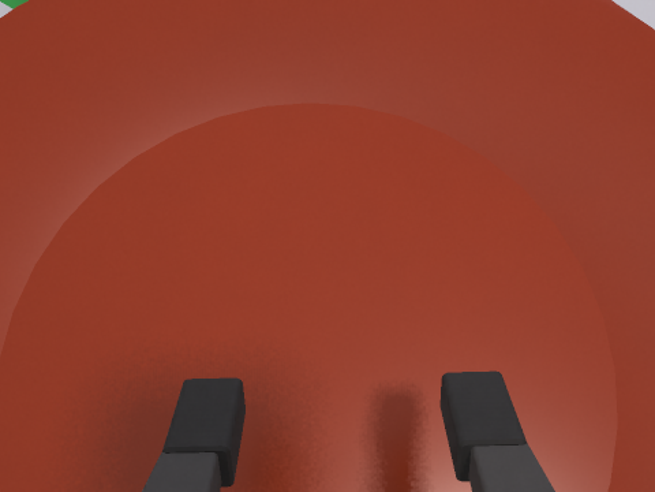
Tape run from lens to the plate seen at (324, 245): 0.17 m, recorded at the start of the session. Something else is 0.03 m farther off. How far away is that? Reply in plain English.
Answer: That comes to 0.2 m.
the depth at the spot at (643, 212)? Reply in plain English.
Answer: Depth: 0.164 m.
